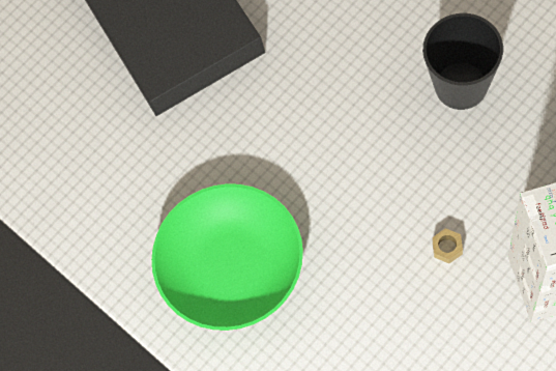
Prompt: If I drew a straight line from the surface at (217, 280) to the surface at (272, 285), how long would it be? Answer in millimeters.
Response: 51

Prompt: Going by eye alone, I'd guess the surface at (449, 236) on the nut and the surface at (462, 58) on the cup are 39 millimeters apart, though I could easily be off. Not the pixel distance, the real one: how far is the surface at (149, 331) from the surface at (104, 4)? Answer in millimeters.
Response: 322

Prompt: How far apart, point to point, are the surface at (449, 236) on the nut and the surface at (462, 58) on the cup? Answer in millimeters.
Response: 176

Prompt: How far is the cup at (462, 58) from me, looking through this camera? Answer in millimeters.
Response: 1184

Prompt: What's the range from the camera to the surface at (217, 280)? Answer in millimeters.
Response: 1144

